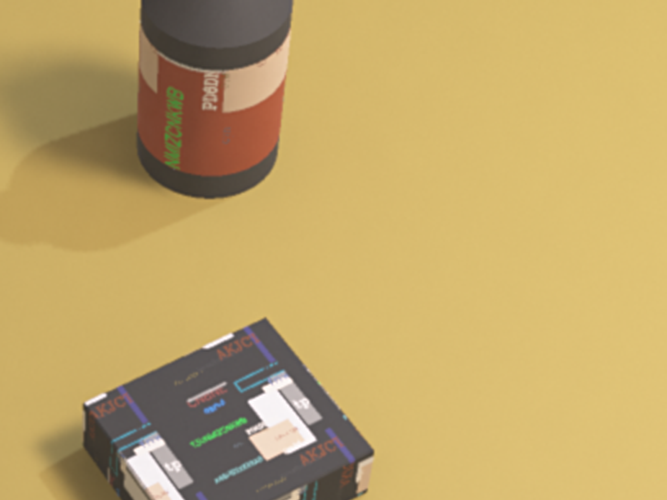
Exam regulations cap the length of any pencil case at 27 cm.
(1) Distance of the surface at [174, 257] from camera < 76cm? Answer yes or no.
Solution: No
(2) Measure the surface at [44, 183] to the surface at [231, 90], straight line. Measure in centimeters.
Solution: 10.1
